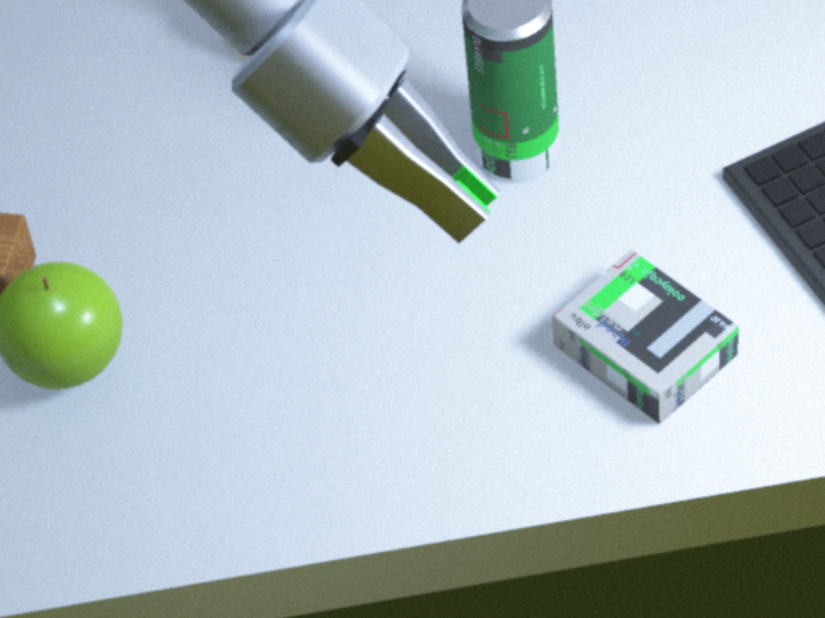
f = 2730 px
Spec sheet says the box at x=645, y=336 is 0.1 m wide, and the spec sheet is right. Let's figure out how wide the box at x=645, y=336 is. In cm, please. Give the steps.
Actual size ≈ 10.0 cm (your figure)
So the width is 10.0 cm.
